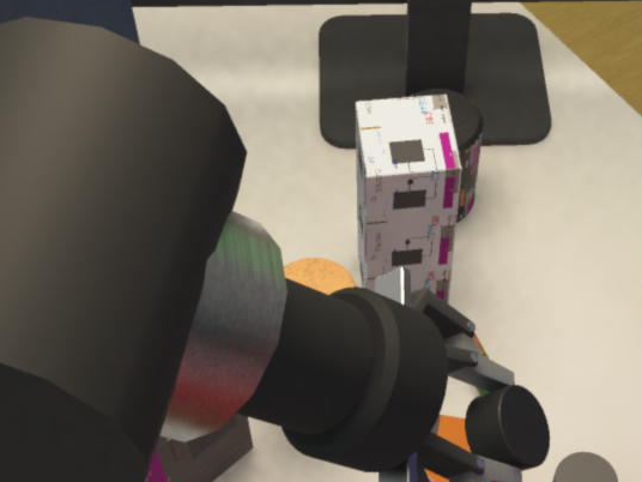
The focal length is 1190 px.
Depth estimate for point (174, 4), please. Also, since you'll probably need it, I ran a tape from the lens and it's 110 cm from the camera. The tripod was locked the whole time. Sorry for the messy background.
The camera sees point (174, 4) at a depth of 110 cm.
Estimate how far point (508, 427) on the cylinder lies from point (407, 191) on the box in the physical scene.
The direct distance between point (407, 191) on the box and point (508, 427) on the cylinder works out to 36.1 cm.
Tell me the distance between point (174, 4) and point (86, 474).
The Euclidean distance from point (174, 4) to point (86, 474) measures 77.6 cm.
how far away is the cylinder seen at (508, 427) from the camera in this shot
The depth of the cylinder seen at (508, 427) is 54.4 cm.
